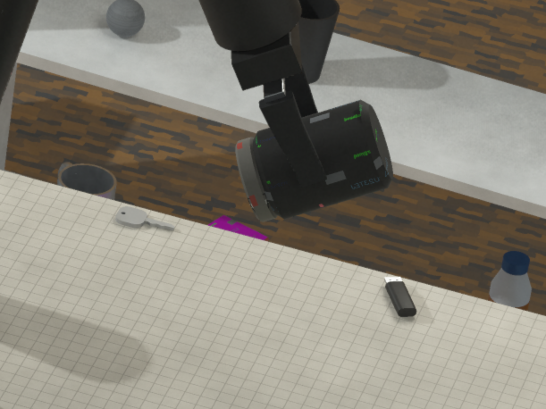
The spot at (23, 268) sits 4.2 metres from the camera.
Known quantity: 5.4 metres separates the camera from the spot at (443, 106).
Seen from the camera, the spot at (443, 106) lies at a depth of 5.4 metres.
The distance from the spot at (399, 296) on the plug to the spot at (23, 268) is 0.3 metres.
